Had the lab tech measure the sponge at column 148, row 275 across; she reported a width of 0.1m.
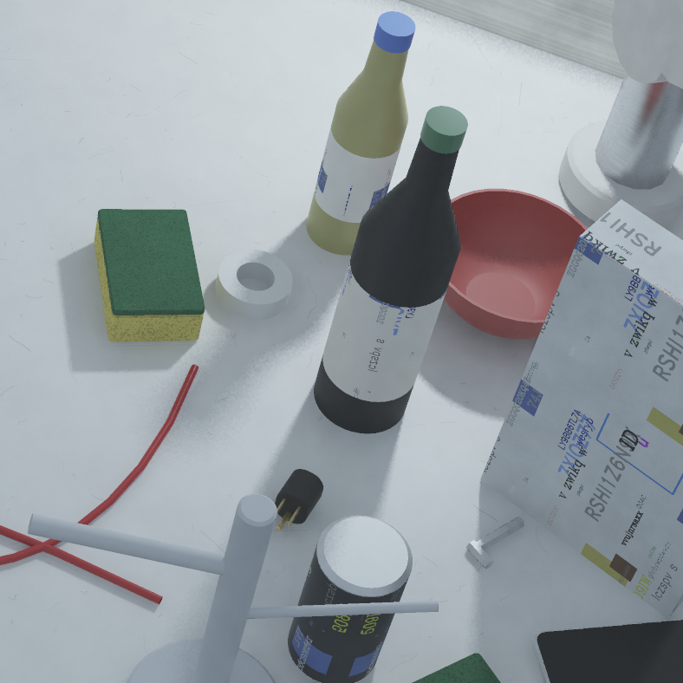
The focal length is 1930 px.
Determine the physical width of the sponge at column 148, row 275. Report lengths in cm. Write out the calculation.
Actual span ≈ 10.0 cm (your figure)
There's nothing to calculate: the width is 10.0 cm.
